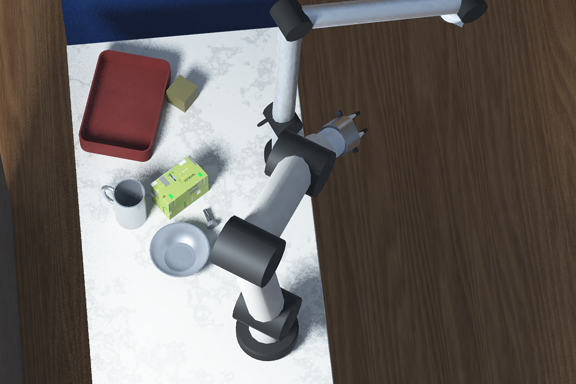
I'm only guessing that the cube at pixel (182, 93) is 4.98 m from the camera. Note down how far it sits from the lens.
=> 5.74 m
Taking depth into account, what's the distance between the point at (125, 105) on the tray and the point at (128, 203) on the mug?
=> 0.24 m
